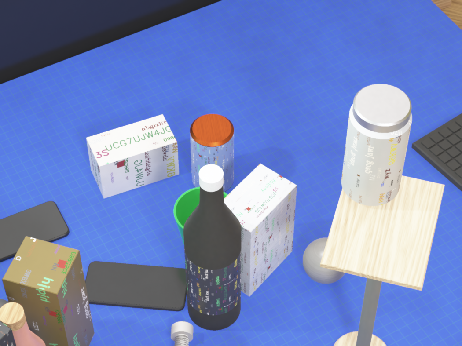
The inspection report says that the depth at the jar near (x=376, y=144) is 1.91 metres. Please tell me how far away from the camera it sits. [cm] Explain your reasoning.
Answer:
Distance from the camera = 191.0 cm (from the question)
Answer: 191.0 cm
